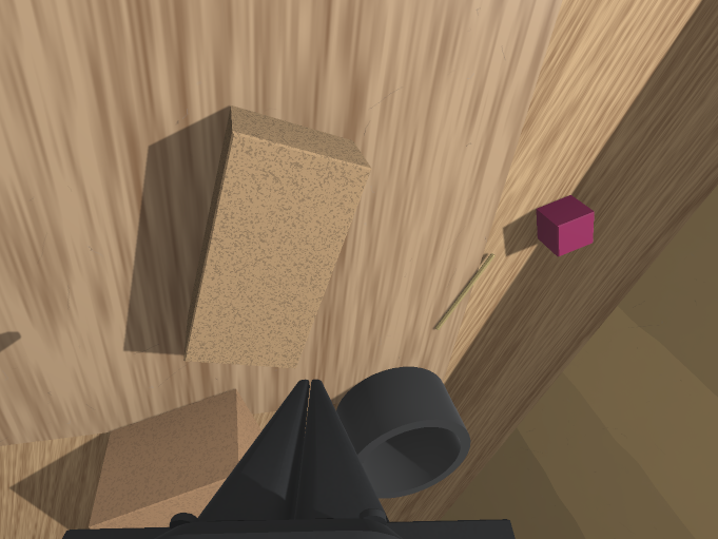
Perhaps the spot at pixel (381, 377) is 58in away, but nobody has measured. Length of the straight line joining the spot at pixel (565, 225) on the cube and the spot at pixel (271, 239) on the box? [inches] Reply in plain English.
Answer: Roughly 6.8in.
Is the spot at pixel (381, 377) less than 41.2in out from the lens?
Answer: Yes
